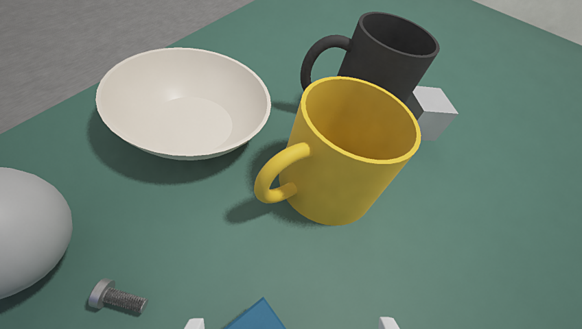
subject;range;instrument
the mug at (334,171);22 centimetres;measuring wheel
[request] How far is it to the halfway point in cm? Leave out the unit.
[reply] 11
